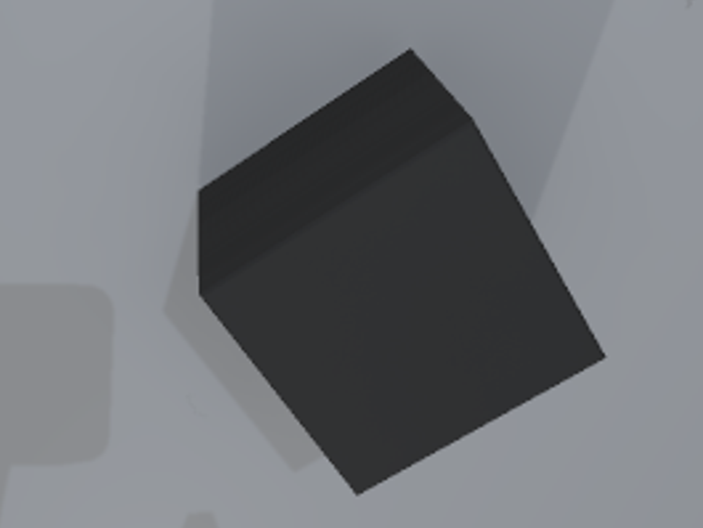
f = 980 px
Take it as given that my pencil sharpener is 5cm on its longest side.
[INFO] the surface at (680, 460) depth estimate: 25.4cm
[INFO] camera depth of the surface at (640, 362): 24cm
